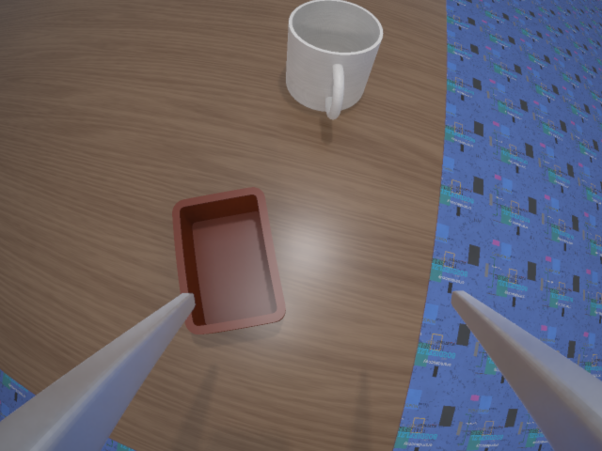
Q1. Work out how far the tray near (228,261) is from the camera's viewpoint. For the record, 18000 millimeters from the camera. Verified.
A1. 18000 millimeters can't be right. It looks like about 285 millimeters.

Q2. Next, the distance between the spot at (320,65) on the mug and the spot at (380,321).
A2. 240 millimeters

